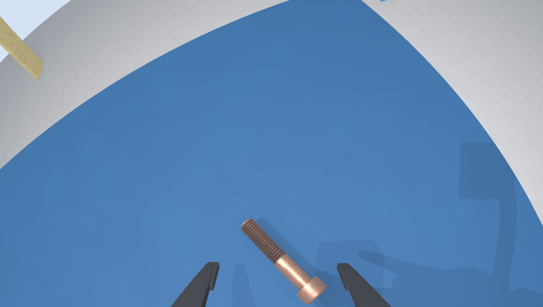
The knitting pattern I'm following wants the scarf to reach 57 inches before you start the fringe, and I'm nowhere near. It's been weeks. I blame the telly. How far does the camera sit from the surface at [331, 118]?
9.1 inches
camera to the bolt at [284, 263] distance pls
6.8 inches
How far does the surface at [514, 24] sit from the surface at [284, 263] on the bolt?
93.2 inches
